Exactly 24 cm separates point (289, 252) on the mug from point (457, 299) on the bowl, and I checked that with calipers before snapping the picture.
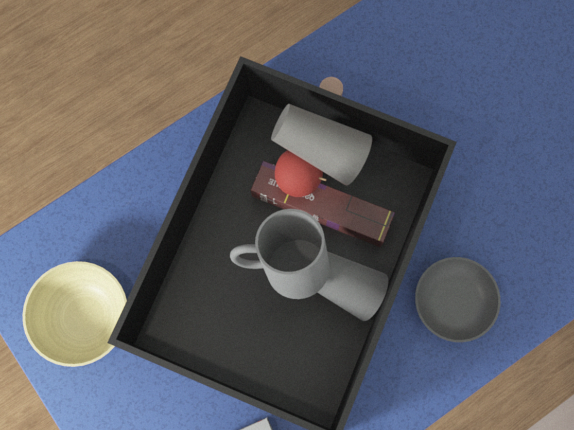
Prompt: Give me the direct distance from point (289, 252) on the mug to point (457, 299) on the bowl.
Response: According to the information above, 24 cm.

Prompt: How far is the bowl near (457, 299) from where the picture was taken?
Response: Depth: 105.2 cm.

